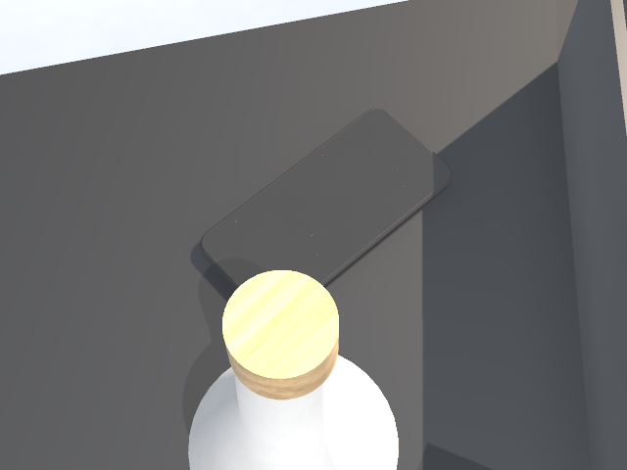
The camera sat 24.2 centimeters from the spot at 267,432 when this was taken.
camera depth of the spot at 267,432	24.2 centimeters.
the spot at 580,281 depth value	48.4 centimeters.
